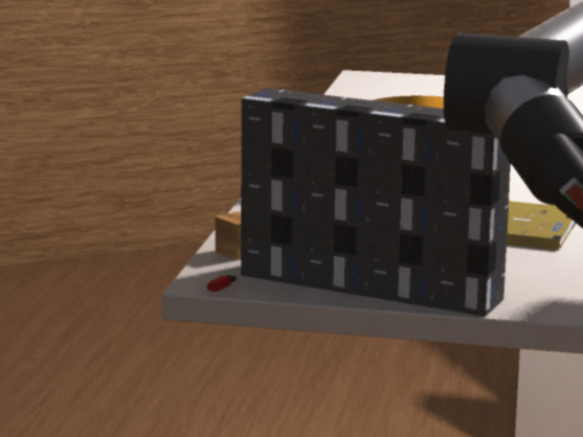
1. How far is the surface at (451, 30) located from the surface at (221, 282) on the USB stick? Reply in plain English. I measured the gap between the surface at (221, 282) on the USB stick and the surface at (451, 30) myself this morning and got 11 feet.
A straight line from the surface at (221, 282) on the USB stick to the surface at (451, 30) would be 11 feet long.
